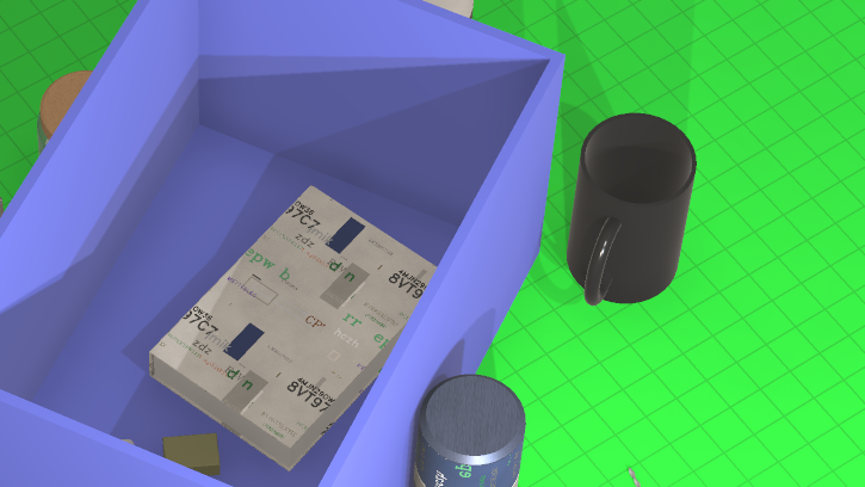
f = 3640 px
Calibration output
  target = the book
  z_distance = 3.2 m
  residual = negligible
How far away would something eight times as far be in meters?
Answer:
25.6
